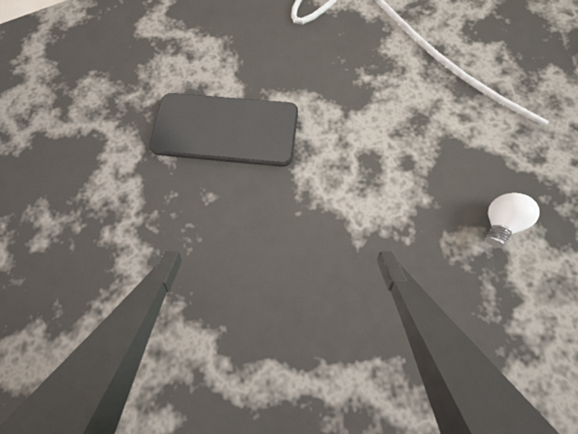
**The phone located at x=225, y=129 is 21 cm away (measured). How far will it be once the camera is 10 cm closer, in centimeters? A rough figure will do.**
11 cm

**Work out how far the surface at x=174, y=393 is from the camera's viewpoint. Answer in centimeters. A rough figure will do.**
approx. 17 cm

